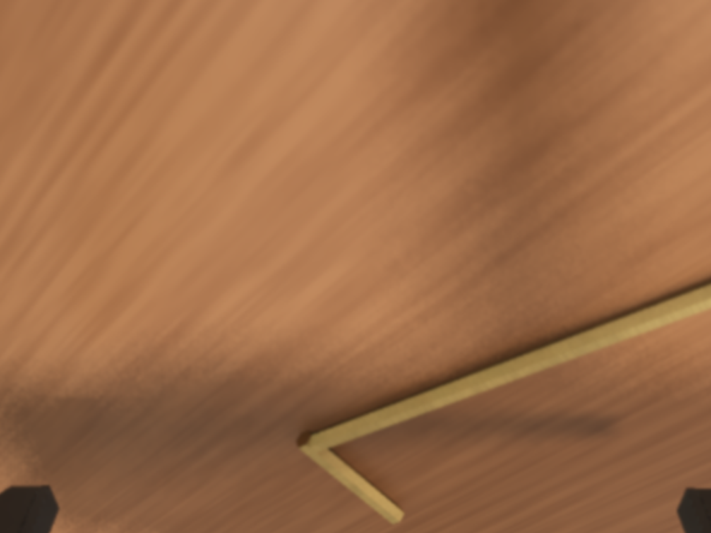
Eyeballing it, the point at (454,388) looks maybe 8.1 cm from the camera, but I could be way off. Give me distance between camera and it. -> 10.4 cm.
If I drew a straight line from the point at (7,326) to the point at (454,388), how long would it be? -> 6.4 cm.
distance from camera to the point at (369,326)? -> 10 cm.
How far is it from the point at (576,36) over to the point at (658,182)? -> 2.1 cm.
